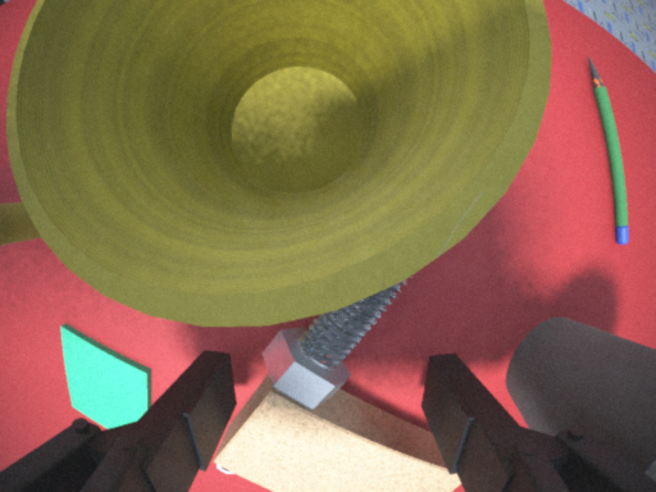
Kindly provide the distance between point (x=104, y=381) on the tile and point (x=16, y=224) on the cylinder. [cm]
~8.3 cm.
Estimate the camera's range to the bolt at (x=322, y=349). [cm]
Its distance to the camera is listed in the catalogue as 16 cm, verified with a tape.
16 cm.
